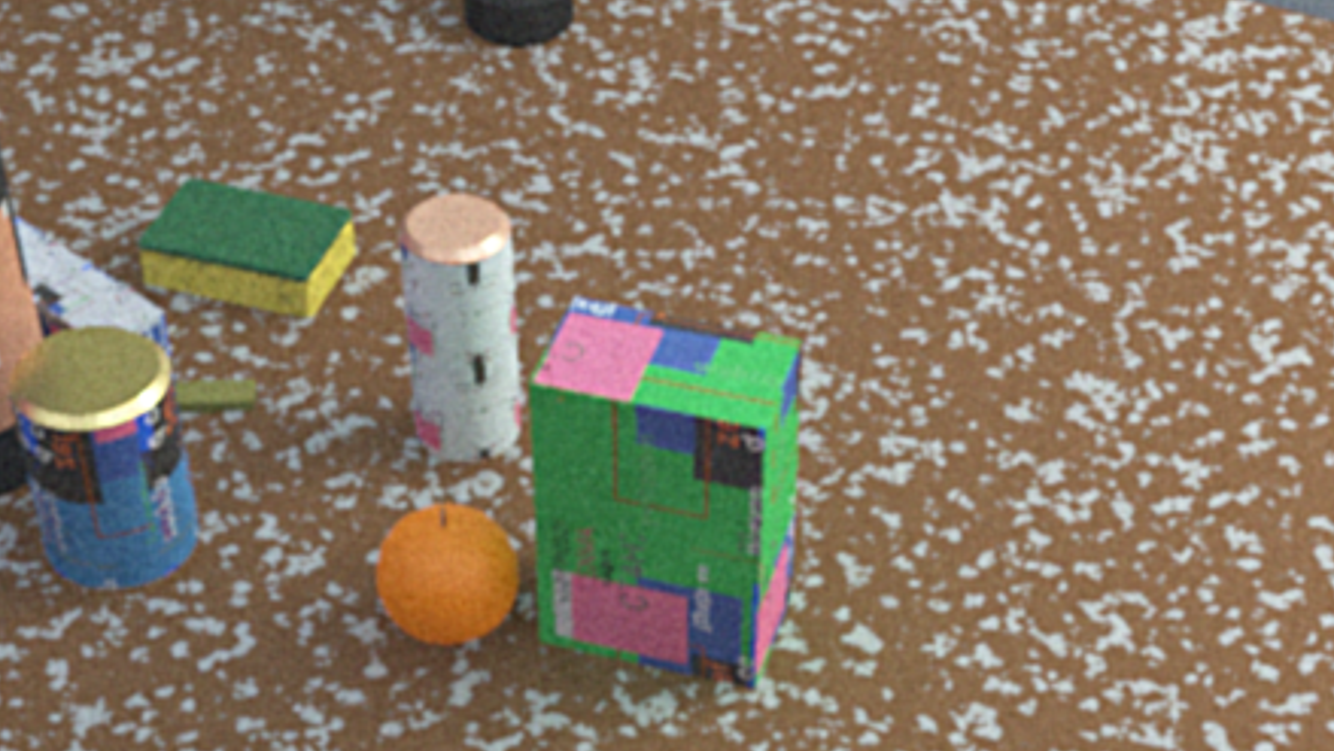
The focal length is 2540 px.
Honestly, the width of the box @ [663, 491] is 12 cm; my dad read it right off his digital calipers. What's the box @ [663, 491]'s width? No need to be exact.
12 cm
